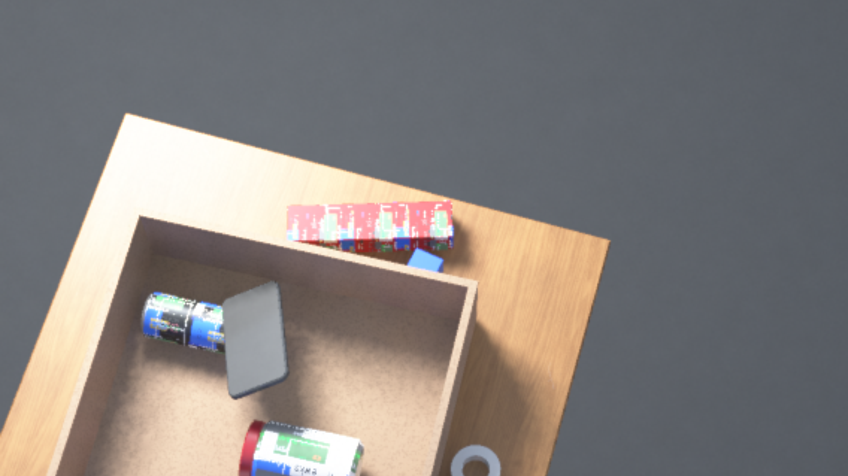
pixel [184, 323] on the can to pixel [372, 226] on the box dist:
0.25 metres
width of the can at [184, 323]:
0.05 metres
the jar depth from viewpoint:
2.08 metres
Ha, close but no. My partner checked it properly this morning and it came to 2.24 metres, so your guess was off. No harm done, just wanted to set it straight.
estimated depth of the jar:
2.24 metres
